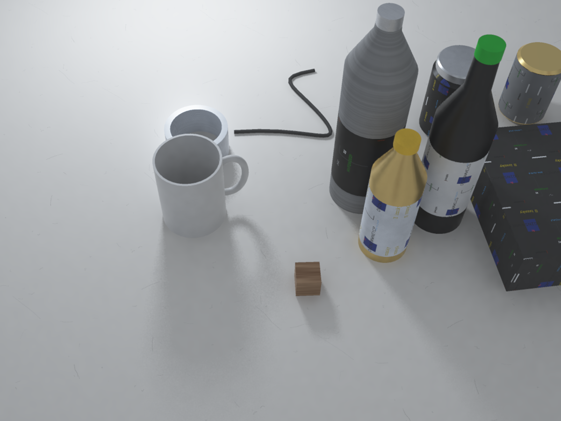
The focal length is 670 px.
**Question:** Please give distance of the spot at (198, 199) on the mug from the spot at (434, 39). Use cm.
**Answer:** 58 cm

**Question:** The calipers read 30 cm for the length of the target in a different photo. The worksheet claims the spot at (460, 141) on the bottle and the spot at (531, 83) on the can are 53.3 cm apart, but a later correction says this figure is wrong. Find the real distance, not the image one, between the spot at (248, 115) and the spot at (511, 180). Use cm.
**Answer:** 41.4 cm

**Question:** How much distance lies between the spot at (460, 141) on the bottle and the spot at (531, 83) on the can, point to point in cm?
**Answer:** 28.6 cm

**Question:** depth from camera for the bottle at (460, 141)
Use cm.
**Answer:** 79.2 cm

